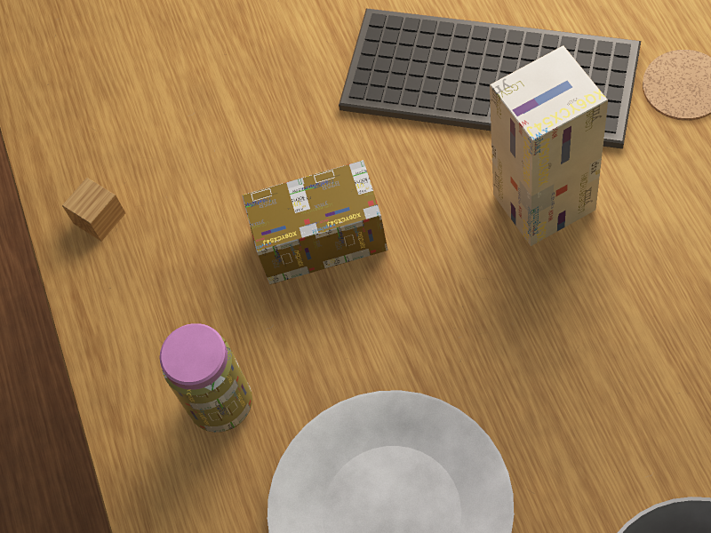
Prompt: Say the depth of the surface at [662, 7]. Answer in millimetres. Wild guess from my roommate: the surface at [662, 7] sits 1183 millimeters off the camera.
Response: 1381 millimeters

